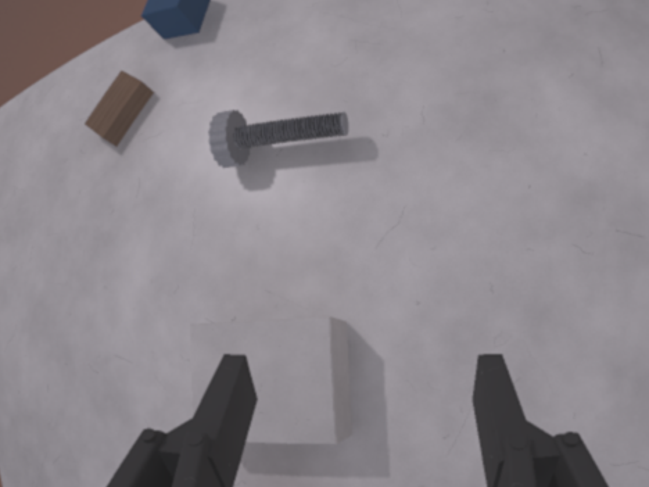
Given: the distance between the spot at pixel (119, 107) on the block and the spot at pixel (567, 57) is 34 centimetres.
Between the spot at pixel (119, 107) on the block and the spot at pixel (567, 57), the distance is 34 centimetres.
